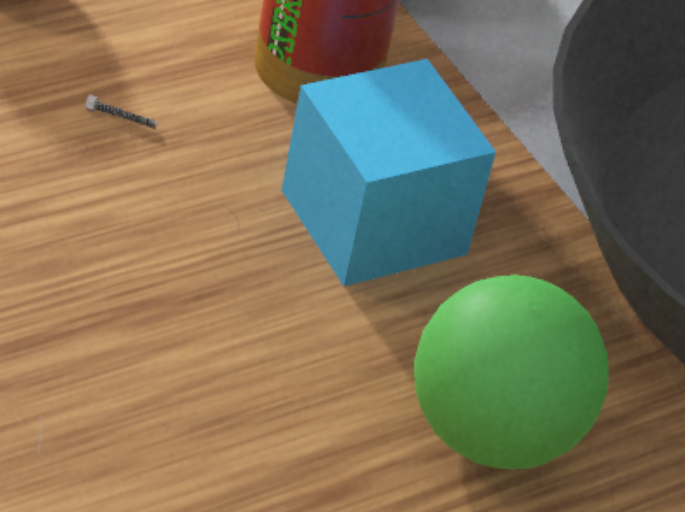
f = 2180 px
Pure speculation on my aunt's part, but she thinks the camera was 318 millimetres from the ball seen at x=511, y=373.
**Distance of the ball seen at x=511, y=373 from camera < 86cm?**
Yes.

